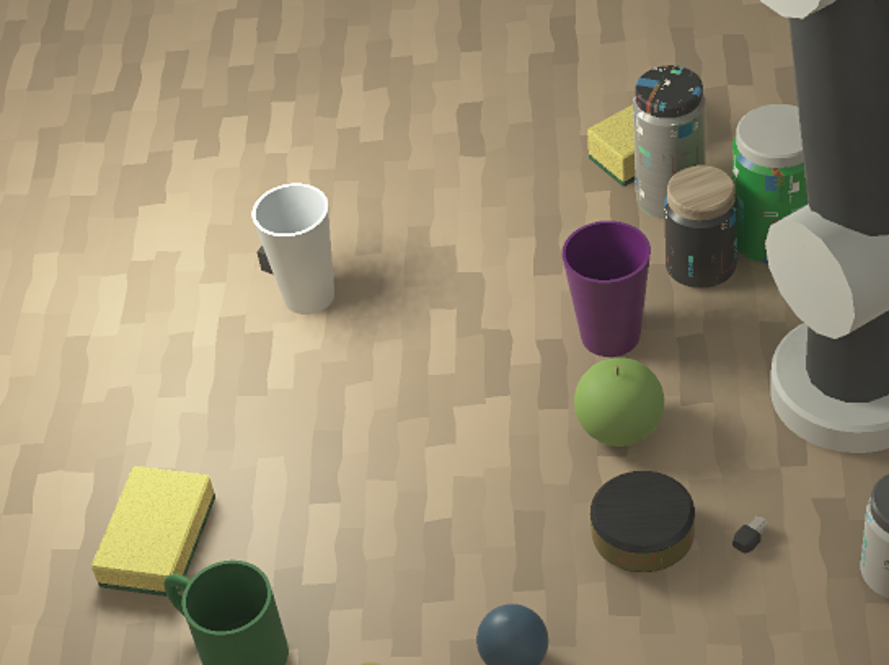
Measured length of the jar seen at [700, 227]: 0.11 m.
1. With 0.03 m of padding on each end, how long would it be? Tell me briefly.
That comes to 0.17 m.
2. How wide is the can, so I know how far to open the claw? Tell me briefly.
The can measures 0.08 m across.
